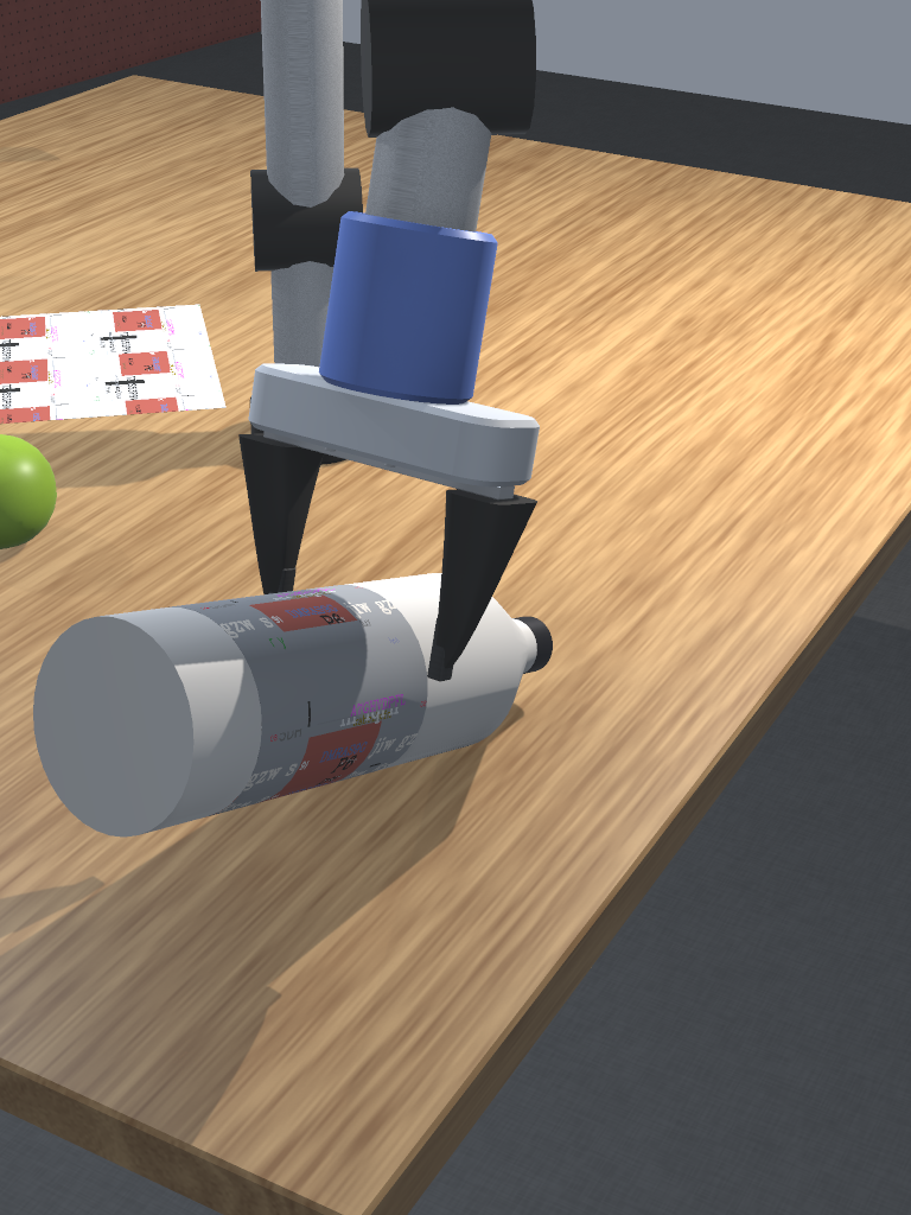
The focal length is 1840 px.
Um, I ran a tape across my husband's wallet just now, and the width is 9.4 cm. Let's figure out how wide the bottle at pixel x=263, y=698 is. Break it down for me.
Depth ~ 79.3 cm
Edge pixels: (270, 595), (317, 786)
Apparent span = sqrt((317 - 270)**2 + (786 - 595)**2) = 197 px
Actual span = depth * apparent span / focal length = 79.3 * 197 / 1840 = 8.5 cm
